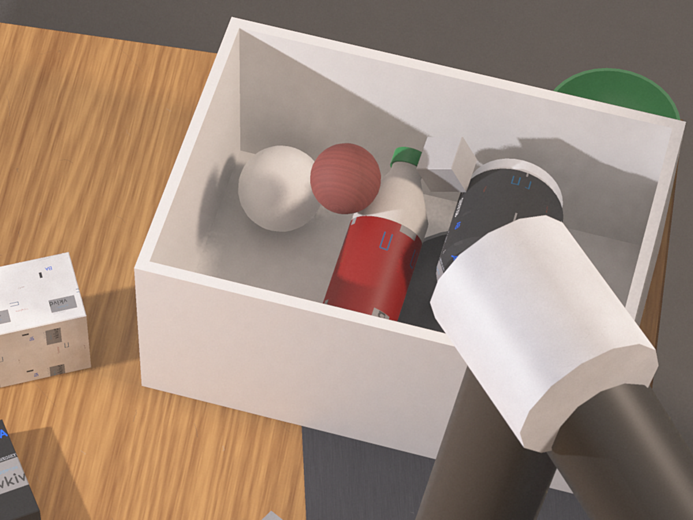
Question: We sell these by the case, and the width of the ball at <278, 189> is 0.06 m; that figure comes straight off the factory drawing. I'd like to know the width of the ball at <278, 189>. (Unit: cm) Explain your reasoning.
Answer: True size = 6.0 cm (your figure)
There's nothing to calculate: the width is 6.0 cm.
